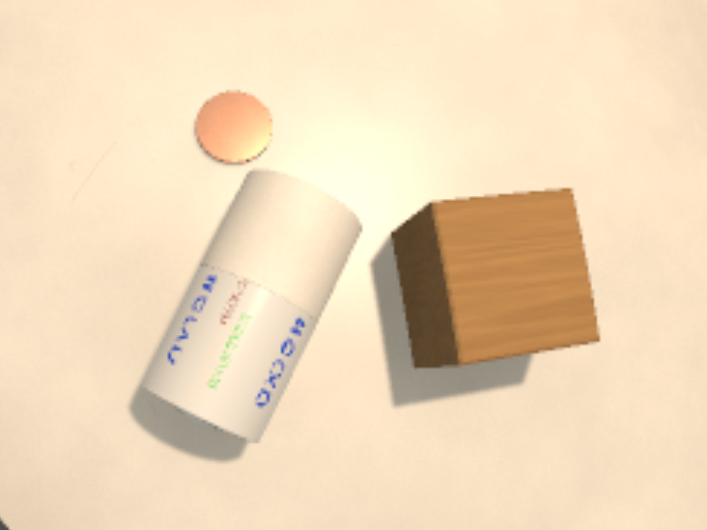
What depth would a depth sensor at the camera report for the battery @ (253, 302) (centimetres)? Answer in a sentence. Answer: It's roughly 16.5 cm from the lens.
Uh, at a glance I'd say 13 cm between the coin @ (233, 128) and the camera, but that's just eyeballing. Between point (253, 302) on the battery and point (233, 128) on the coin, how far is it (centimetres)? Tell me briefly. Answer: Close to 6.1 cm.
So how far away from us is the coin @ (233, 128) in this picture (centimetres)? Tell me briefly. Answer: 20.3 cm, roughly.
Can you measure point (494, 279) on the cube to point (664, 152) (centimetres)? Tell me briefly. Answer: approx 10.6 cm
